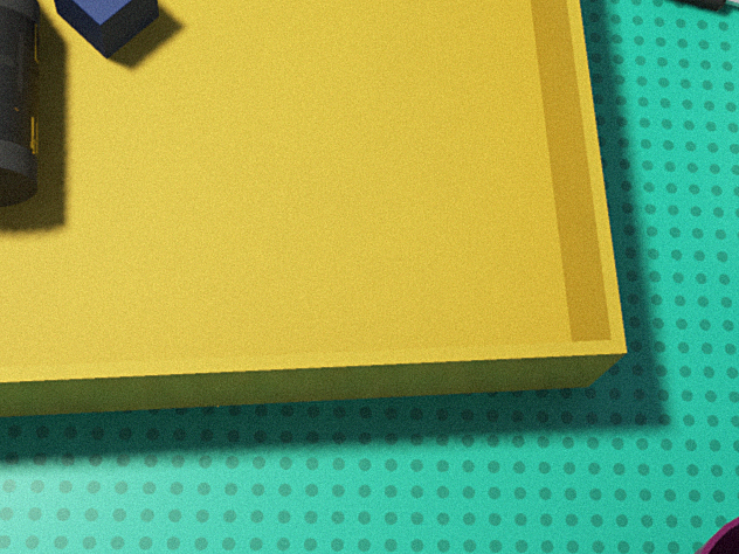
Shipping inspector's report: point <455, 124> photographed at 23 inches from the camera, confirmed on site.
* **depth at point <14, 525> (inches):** 20
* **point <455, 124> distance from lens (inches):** 23
